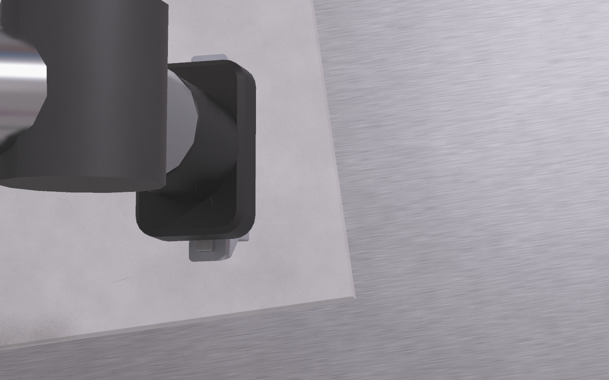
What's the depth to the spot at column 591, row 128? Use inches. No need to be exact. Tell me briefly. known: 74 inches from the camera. No need to estimate: it's 74 inches.
